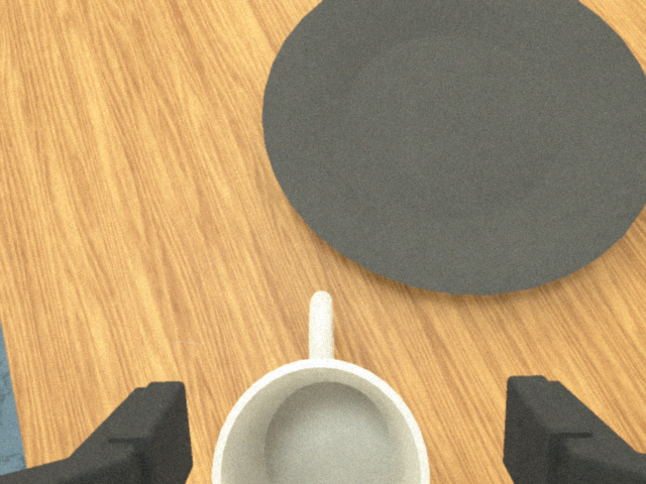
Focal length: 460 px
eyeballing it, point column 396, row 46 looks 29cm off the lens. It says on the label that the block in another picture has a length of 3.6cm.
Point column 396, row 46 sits 35cm from the camera.
